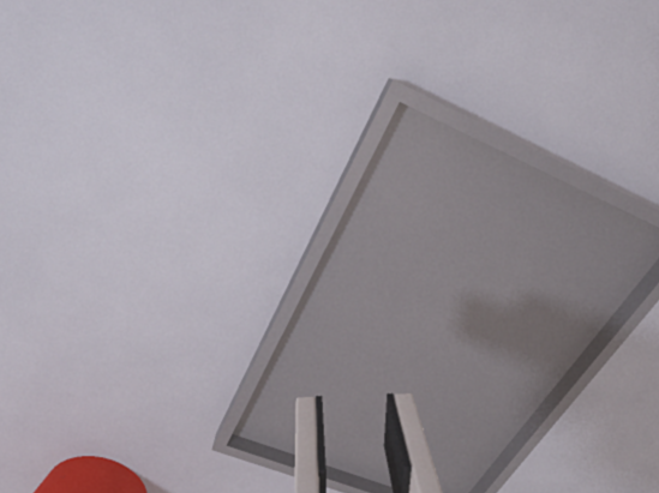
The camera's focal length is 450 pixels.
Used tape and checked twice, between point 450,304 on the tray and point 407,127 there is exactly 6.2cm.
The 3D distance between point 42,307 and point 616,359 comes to 20.5cm.
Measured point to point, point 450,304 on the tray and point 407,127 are 6.2cm apart.
